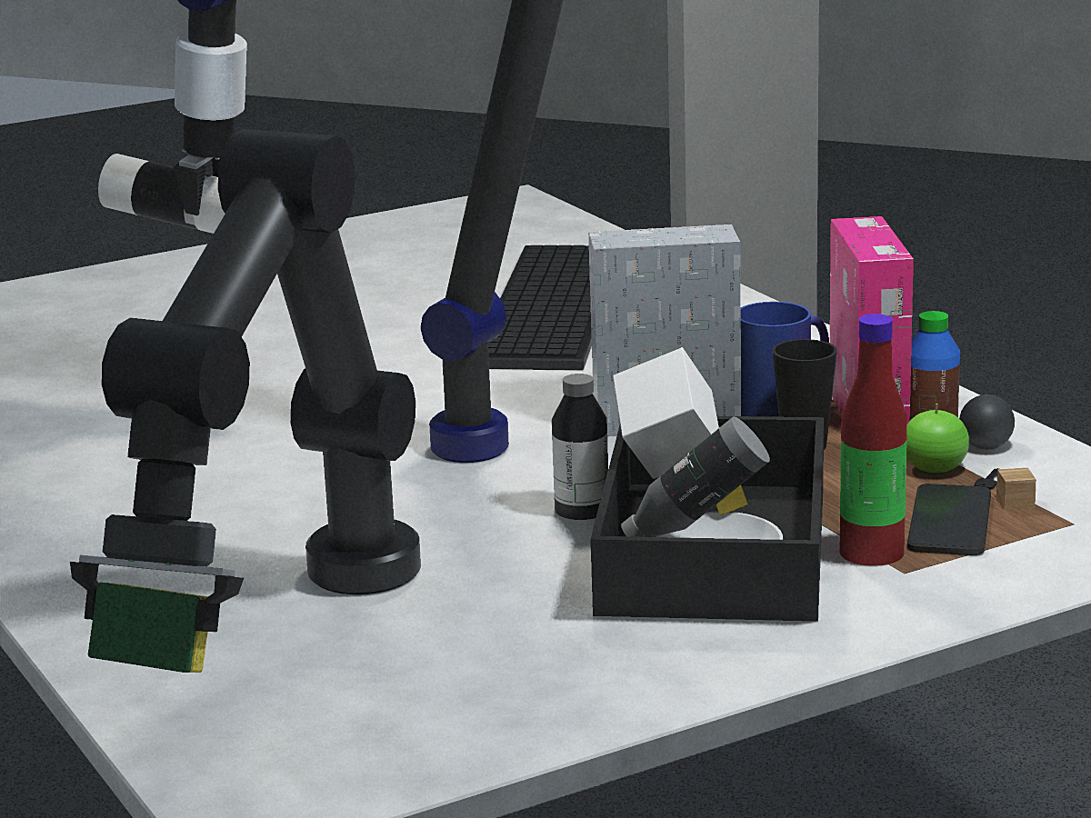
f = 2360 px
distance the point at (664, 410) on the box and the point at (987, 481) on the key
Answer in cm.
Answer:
37
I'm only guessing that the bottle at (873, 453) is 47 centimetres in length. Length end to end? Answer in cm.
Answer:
24
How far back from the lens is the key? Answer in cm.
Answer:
235
